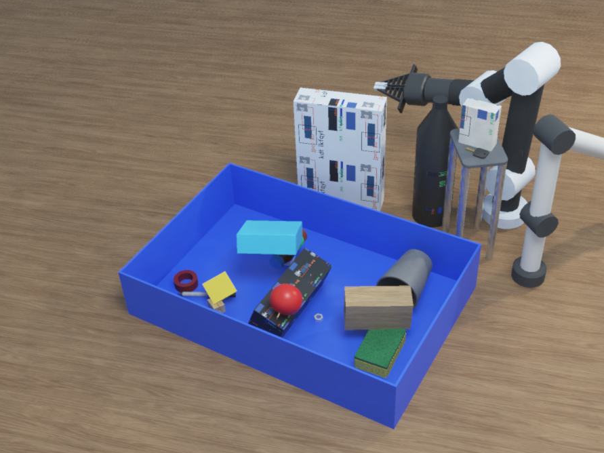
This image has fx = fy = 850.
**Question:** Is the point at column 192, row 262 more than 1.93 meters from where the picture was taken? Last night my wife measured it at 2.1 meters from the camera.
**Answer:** yes

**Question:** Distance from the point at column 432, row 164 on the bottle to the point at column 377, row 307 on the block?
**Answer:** approximately 0.42 meters

